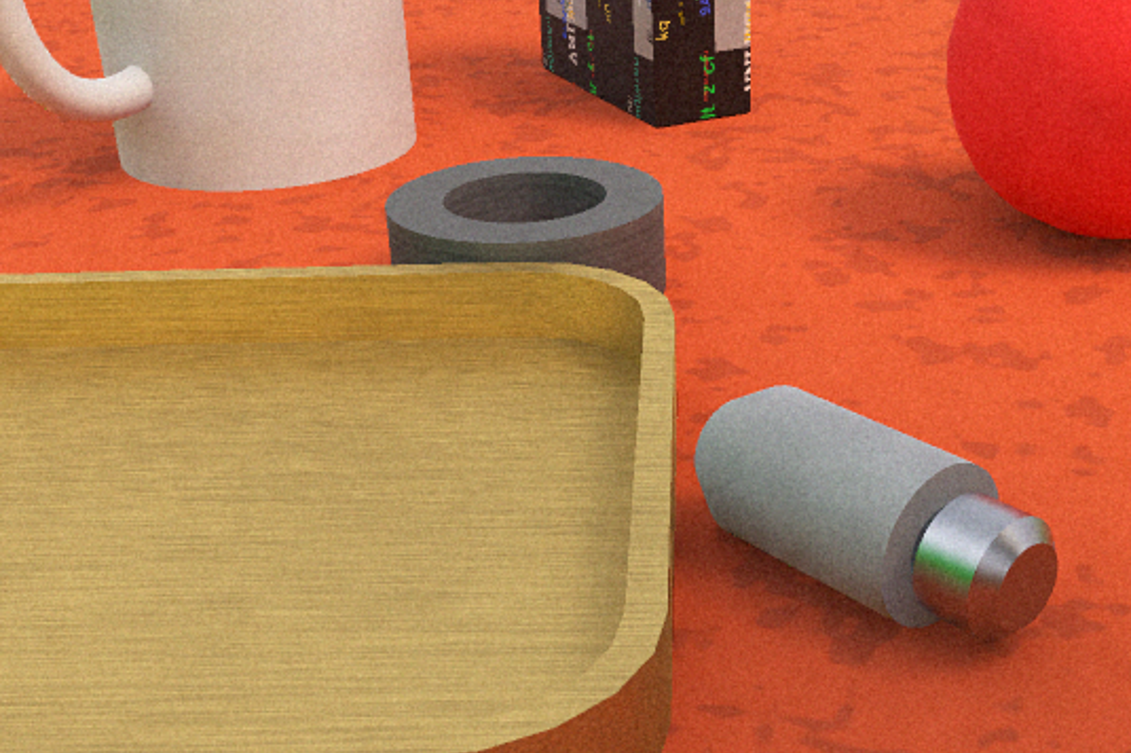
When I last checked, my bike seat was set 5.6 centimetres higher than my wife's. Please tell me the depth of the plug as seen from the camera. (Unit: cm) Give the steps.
True size ≈ 2.2 cm
Opposite edges: (837, 591), (913, 438)
Size in pixels = √((913 - 837)² + (591 - 438)²) = 171 px
Focal length ≈ 1660 px
Depth = focal length × true size / size in pixels = 1660 × 2.2 / 171 = 21.4 cm
